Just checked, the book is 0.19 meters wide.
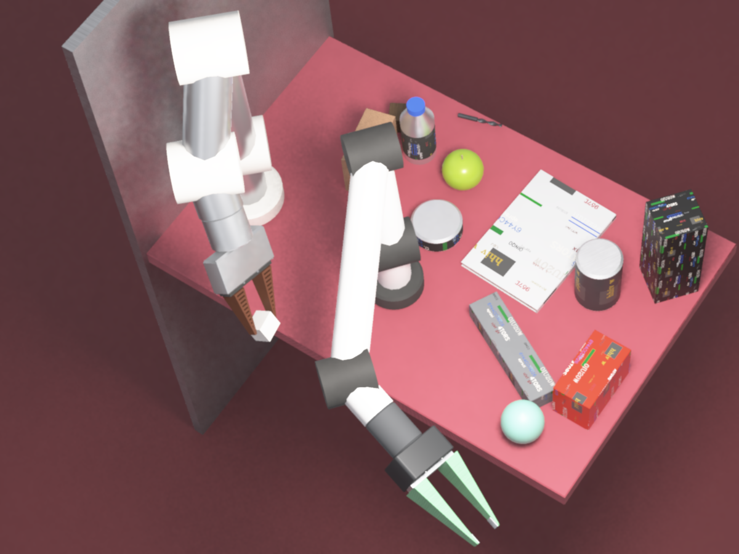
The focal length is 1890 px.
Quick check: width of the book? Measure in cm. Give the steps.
Physical size = 19.0 cm (given)
So the width is 19.0 cm.
